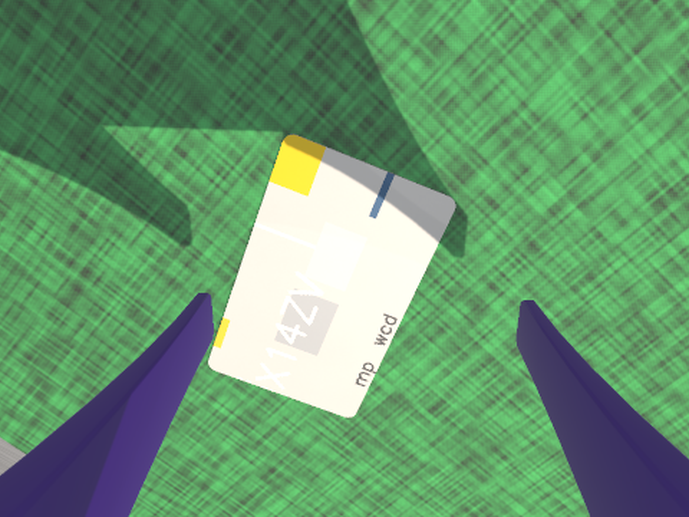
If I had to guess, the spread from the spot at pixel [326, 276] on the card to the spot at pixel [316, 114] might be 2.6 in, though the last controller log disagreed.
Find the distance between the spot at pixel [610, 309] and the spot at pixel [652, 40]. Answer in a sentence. A straight line from the spot at pixel [610, 309] to the spot at pixel [652, 40] would be 3.1 in long.
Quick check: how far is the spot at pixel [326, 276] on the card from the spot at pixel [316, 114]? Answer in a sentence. The Euclidean distance from the spot at pixel [326, 276] on the card to the spot at pixel [316, 114] measures 2 in.
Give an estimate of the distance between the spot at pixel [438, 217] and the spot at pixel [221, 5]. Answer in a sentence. The Euclidean distance from the spot at pixel [438, 217] to the spot at pixel [221, 5] measures 3.3 in.
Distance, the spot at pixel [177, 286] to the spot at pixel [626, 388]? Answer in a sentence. The 3D distance between the spot at pixel [177, 286] and the spot at pixel [626, 388] comes to 6 in.
